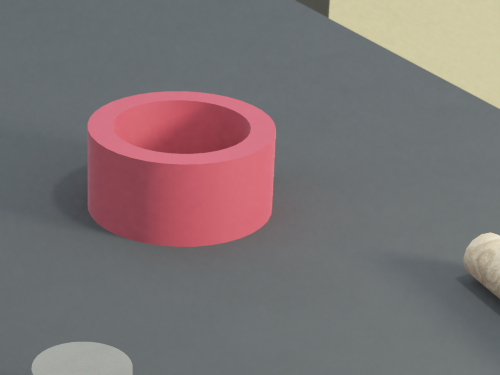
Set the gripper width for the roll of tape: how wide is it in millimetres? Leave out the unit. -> 101
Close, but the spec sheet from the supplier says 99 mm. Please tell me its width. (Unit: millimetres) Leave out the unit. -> 99
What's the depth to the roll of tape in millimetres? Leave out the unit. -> 883
